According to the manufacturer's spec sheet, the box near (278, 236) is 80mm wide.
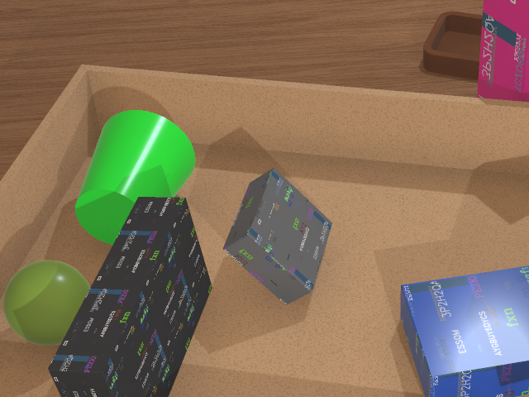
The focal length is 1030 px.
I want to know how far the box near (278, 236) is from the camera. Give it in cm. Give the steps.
True size ≈ 8.0 cm (from the question)
Endpoints: (241, 202), (317, 269)
Apparent size = sqrt((317 - 241)^2 + (269 - 202)^2) = 101 px
Distance from the camera = focal length * true size / apparent size = 1030 * 8.0 / 101 = 81.6 cm
